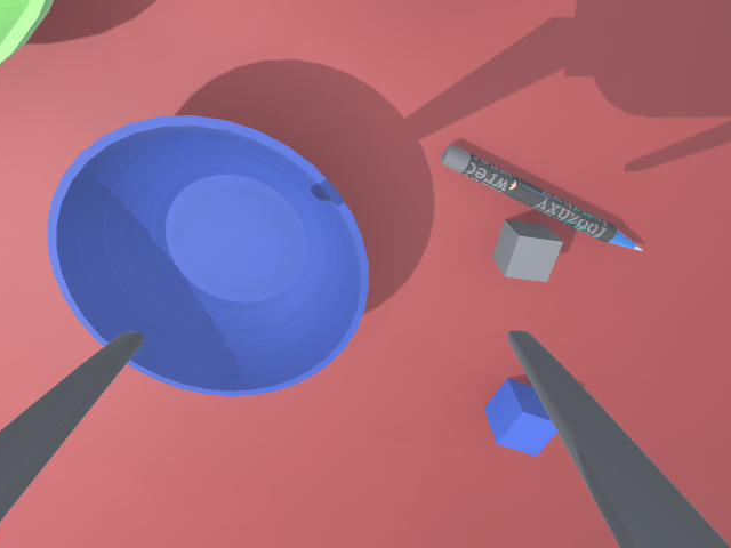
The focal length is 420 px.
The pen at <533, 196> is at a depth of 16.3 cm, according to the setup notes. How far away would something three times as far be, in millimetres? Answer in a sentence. That would be 489 mm.
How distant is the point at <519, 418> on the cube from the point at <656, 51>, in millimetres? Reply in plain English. Straight-line distance, the point at <519, 418> on the cube to the point at <656, 51>: 157 mm.
